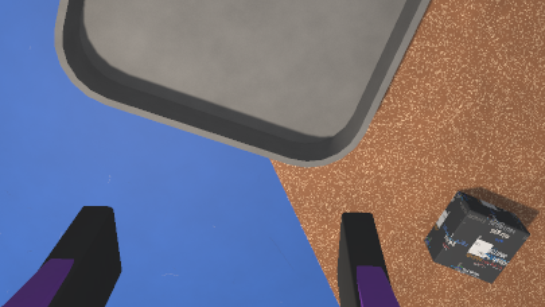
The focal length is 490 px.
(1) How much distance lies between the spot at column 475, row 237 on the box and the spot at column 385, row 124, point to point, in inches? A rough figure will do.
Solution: 5
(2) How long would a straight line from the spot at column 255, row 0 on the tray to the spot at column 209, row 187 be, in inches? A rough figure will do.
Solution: 7
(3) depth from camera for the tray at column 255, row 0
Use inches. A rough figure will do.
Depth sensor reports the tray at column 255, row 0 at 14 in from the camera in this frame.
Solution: 14
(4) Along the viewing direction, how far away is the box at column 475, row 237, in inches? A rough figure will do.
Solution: 16
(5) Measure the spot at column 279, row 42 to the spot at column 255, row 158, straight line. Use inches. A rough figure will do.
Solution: 4
